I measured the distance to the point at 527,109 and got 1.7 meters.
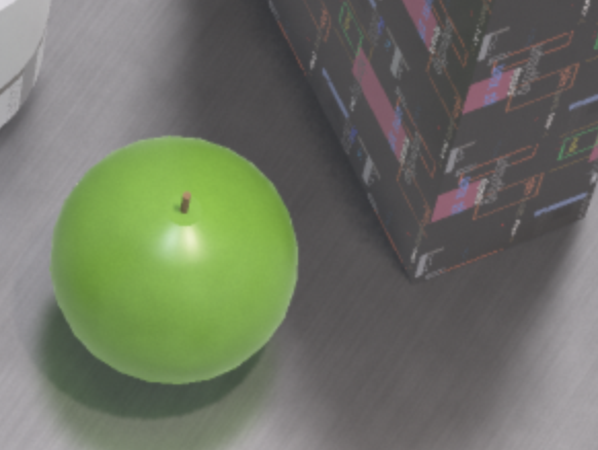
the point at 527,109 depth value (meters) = 1.7
